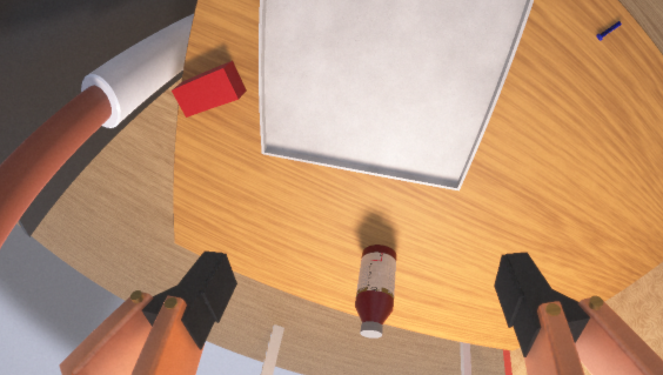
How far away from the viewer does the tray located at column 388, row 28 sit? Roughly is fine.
11 inches, roughly.

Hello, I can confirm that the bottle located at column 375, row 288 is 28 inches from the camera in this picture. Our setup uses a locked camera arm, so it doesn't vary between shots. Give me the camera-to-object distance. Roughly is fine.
The stated value is 28 inches.

